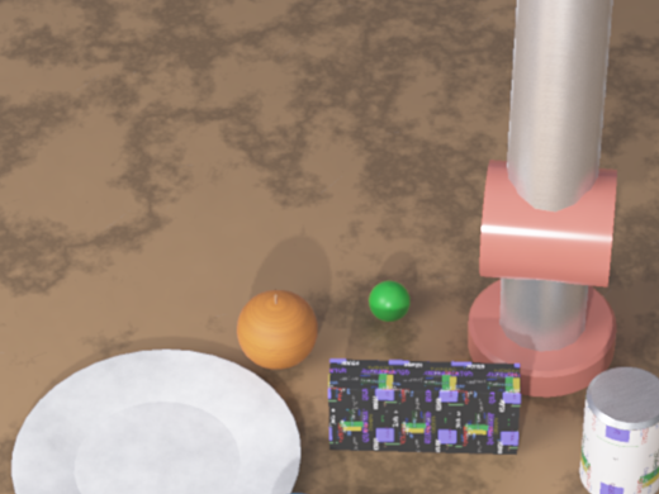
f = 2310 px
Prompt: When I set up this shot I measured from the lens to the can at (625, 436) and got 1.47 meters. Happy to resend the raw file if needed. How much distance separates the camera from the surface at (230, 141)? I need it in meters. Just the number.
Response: 1.79

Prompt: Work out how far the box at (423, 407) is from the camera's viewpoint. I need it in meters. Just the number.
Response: 1.52

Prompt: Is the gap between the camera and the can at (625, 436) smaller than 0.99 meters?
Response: nope

